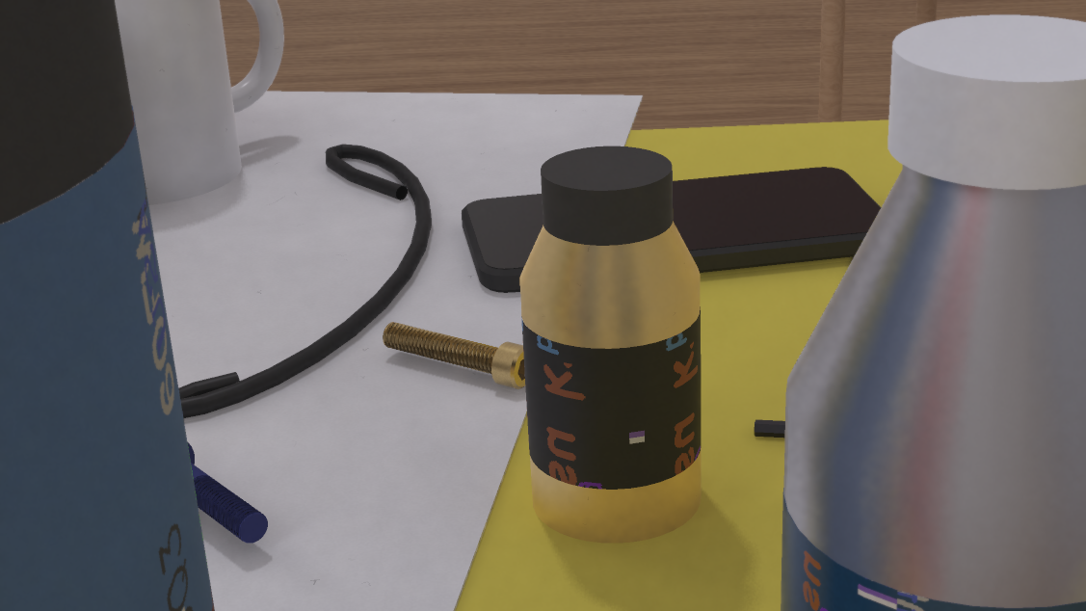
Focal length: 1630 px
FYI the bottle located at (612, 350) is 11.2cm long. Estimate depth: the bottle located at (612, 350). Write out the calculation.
True span ≈ 11.2 cm (your figure)
Opposite edges: (603, 147), (622, 542)
Span in pixels = √((622 − 603)² + (542 − 147)²) = 395 px
Distance from the camera = focal length × true span / span in pixels = 1630 × 11.2 / 395 = 46.2 cm
